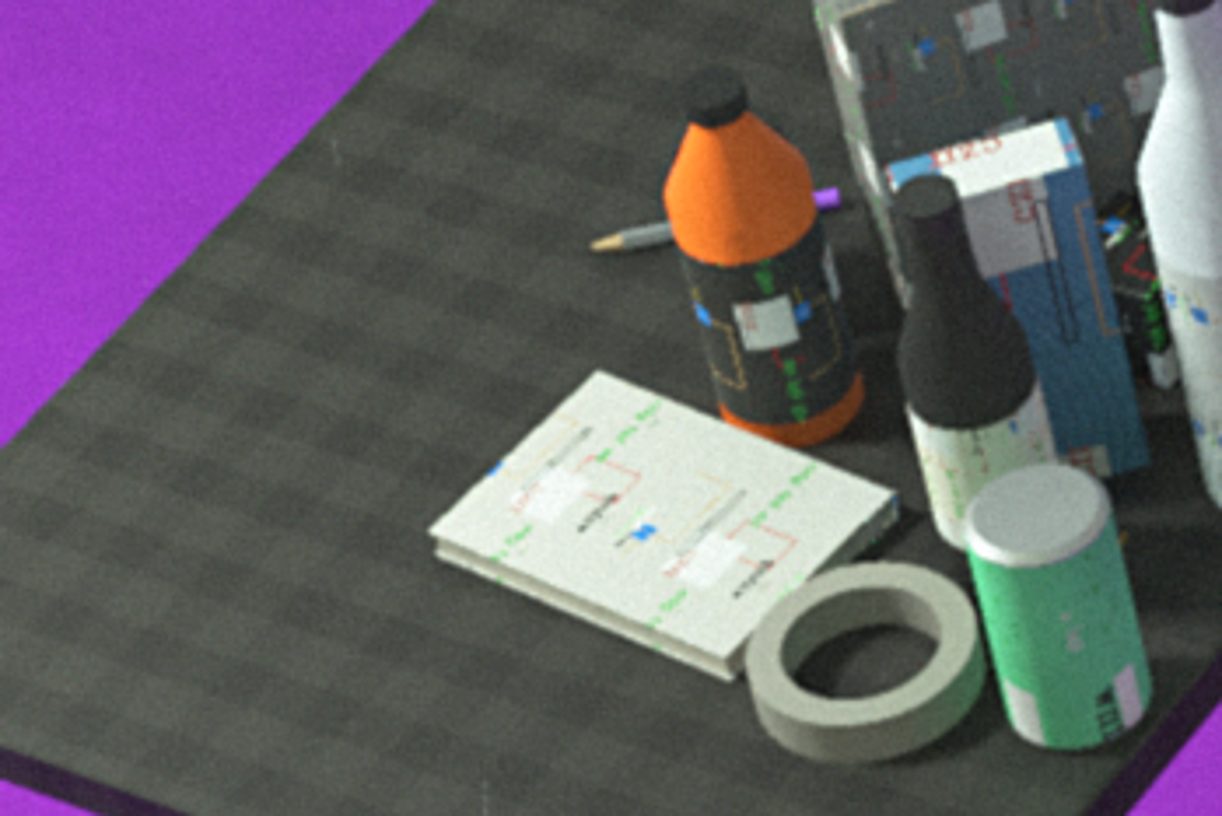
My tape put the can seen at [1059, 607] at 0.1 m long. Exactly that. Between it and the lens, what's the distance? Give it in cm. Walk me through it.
True span ≈ 10.0 cm (given)
Edges: (1024, 467), (1091, 743)
Apparent span = √((1091 - 1024)² + (743 - 467)²) = 284 px
Focal length ≈ 9010 px
Distance = focal length × true span / apparent span = 9010 × 10.0 / 284 = 317.3 cm
